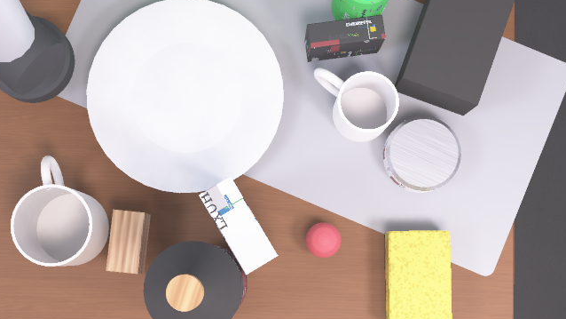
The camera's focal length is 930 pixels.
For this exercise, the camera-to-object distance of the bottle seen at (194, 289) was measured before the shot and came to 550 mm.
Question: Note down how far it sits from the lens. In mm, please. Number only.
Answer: 550

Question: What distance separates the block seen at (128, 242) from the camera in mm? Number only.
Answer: 740

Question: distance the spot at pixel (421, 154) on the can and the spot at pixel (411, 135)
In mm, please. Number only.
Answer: 18

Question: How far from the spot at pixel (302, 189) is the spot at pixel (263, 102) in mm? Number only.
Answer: 80

